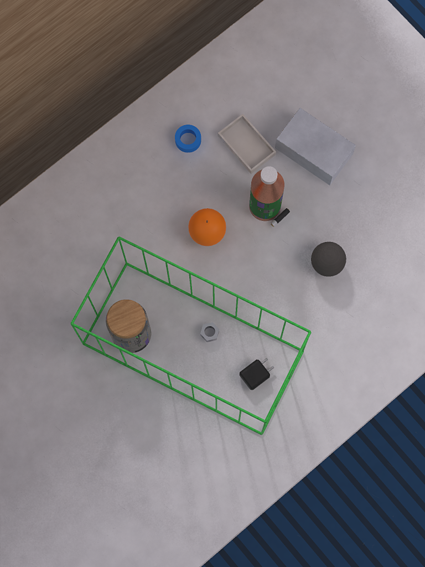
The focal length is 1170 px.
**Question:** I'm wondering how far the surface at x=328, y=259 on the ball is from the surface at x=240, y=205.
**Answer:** 0.22m

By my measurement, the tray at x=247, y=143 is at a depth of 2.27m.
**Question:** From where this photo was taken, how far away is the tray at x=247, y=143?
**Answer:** 2.27m

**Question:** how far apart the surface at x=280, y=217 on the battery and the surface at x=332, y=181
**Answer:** 0.13m

